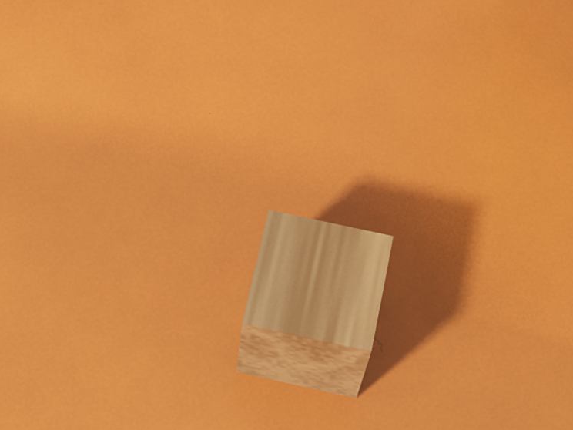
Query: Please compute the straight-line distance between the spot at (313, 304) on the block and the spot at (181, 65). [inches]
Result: 3 inches
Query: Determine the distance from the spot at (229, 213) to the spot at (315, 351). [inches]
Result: 2 inches
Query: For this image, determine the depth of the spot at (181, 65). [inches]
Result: 14 inches
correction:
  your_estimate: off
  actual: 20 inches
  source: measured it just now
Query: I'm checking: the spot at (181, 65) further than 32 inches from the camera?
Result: no
